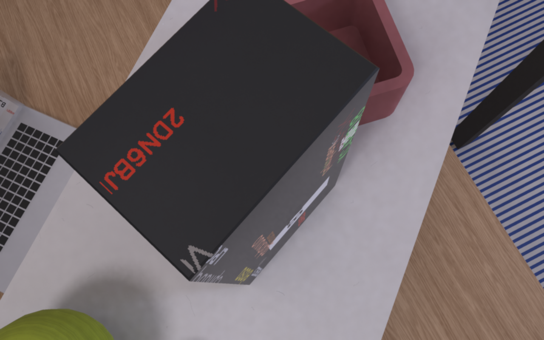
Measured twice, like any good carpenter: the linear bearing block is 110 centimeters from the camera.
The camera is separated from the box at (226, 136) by 14 centimeters.
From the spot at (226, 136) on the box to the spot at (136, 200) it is 4 centimeters.
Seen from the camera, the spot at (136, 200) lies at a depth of 14 centimeters.
